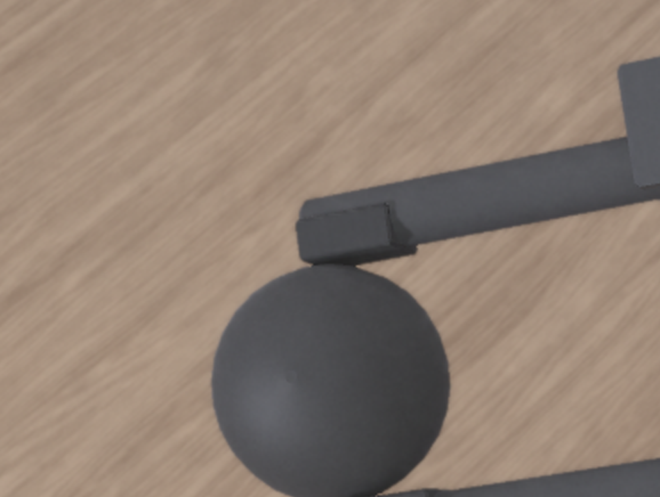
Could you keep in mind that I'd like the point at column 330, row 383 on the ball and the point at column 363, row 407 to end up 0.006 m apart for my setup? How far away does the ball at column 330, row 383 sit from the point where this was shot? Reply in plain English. 0.378 m from the camera.
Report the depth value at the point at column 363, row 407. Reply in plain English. Depth: 0.379 m.
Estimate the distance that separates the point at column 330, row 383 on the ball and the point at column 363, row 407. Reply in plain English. ~0.007 m
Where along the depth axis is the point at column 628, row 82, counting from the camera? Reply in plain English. It's about 0.38 m away.
